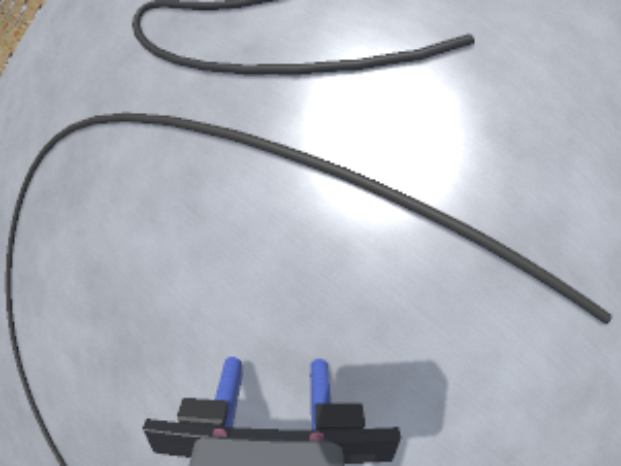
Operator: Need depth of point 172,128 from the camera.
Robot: Its depth is about 0.184m.
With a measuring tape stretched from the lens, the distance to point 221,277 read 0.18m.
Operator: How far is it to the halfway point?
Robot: That comes to 0.09m.
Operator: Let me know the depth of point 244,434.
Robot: The depth is 0.112m.
